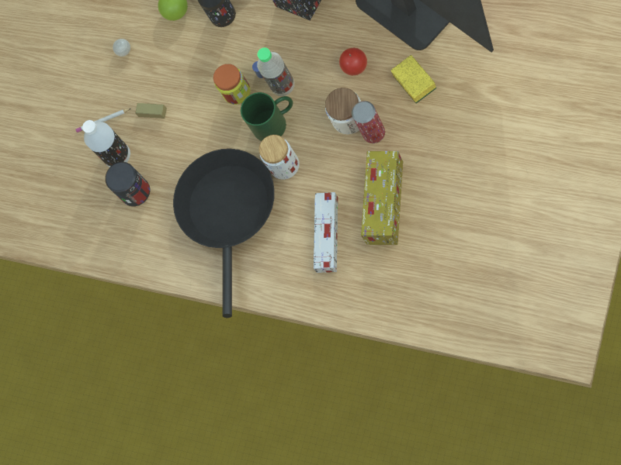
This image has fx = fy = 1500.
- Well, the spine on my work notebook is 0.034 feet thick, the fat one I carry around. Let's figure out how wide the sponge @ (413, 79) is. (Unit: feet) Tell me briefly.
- About 0.2 feet.
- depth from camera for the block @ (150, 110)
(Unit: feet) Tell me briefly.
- Approximately 11.6 feet.
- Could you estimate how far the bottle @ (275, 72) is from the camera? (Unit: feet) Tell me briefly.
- Roughly 11.1 feet.
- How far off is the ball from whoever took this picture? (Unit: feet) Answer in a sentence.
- The camera is 11.8 feet from the ball.
